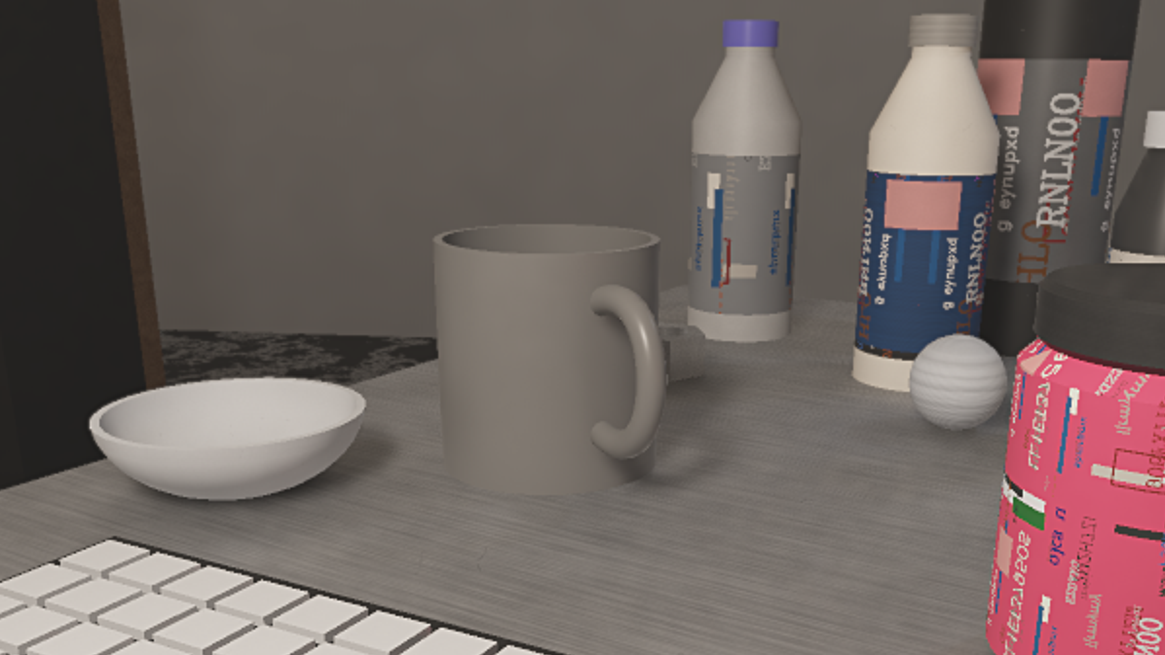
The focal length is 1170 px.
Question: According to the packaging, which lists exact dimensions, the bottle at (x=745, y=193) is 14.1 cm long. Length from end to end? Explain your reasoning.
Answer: Physical size = 14.1 cm (as stated)
There's nothing to calculate: the length is 14.1 cm.
